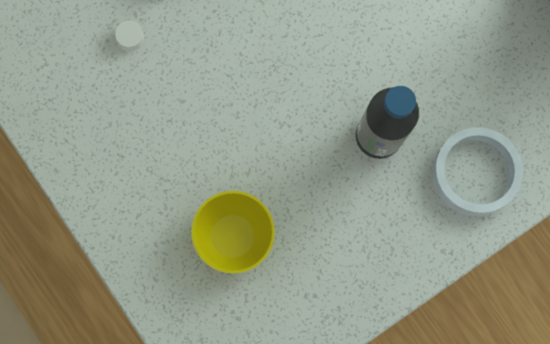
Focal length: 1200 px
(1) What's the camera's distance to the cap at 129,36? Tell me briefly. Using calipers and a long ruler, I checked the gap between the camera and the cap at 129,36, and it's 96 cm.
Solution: The depth of the cap at 129,36 is 96 cm.
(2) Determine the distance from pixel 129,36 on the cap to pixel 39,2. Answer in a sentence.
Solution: In the real scene, pixel 129,36 on the cap and pixel 39,2 are separated by 8 cm, point to point.
